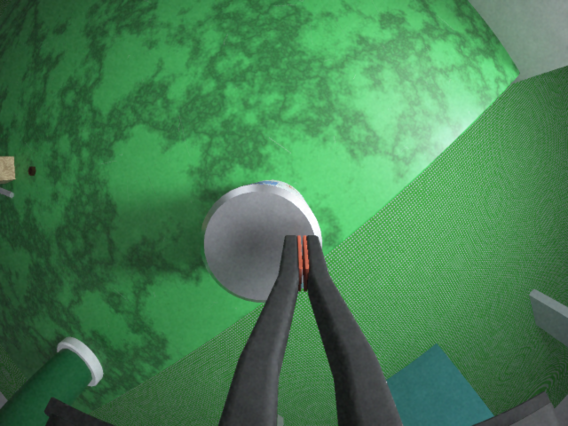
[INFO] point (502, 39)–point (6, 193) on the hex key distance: 757 millimeters.
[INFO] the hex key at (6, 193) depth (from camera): 253 millimeters.
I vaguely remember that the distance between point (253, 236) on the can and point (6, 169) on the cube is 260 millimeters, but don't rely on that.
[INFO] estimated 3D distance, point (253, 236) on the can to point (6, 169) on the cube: 418 millimeters.
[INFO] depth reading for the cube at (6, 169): 239 millimeters.
